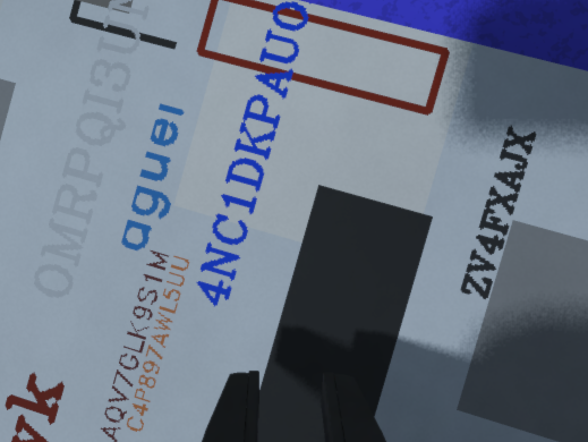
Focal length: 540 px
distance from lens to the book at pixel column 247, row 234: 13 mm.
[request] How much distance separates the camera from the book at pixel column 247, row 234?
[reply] It looks closer to 13 centimetres, so I'd double-check that 13 mm.
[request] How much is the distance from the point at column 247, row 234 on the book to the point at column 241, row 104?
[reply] roughly 3.1 centimetres
